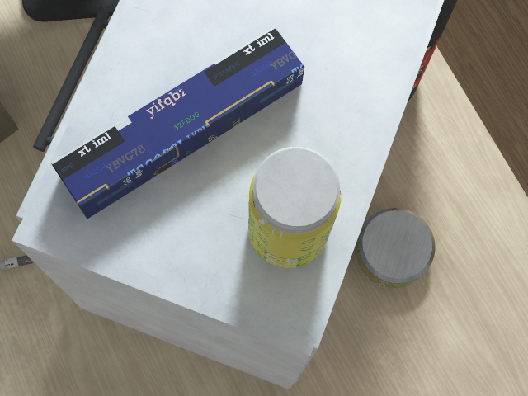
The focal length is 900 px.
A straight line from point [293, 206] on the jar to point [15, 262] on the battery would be 509 millimeters long.
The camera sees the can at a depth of 987 millimeters.
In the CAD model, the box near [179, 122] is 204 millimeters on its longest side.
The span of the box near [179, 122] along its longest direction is 204 millimeters.
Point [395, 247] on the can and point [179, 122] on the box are 382 millimeters apart.
